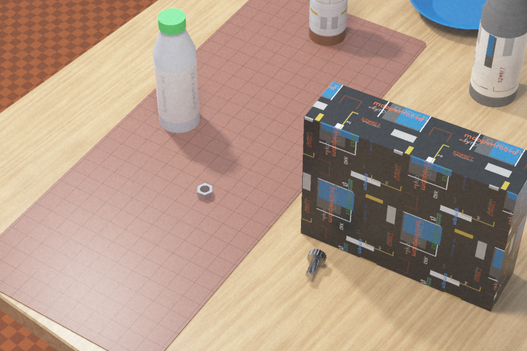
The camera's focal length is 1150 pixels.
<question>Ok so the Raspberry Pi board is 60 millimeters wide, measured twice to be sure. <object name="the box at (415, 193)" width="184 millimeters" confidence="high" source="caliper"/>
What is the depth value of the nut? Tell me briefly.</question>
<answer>The depth of the nut is 1037 millimeters.</answer>
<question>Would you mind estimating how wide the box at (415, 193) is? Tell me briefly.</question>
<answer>Edge to edge, the box at (415, 193) spans 184 millimeters.</answer>
